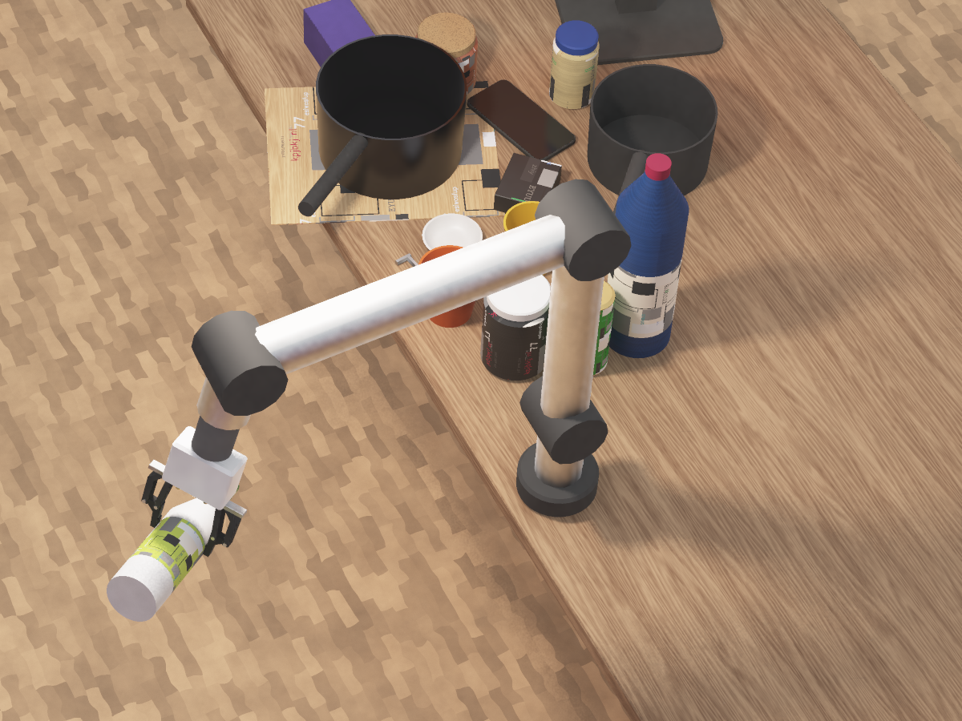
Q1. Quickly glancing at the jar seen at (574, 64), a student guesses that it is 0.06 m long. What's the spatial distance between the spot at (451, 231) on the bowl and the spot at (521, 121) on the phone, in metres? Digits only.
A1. 0.22

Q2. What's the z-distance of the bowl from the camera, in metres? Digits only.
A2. 3.35

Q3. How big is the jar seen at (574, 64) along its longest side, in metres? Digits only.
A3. 0.12

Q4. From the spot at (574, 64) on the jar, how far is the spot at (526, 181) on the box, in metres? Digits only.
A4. 0.19

